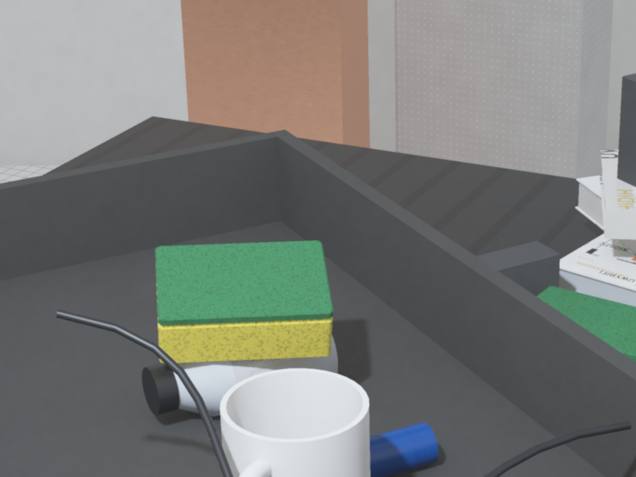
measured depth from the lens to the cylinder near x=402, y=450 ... 85.9 centimetres
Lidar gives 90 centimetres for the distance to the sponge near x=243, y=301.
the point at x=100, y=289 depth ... 111.9 centimetres
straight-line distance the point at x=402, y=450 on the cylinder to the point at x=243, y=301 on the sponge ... 12.9 centimetres
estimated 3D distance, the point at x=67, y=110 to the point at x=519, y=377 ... 257.7 centimetres
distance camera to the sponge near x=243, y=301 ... 90 centimetres
